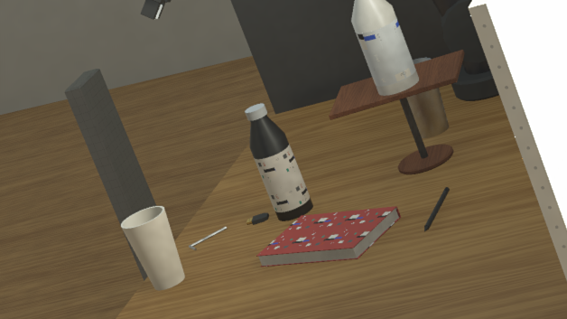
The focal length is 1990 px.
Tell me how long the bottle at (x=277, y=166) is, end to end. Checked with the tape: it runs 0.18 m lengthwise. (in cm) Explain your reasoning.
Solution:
Physical size ≈ 18.0 cm (given)
No estimate is needed, so the answer is 18.0 cm.
